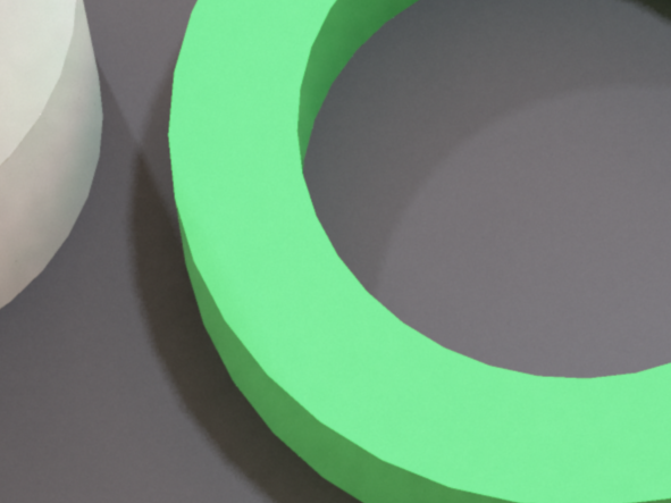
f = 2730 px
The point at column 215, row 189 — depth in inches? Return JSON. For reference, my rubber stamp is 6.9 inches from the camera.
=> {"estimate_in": 14.8}
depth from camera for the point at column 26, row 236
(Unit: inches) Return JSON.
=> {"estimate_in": 15.1}
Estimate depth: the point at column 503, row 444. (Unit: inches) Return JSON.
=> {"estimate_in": 14.2}
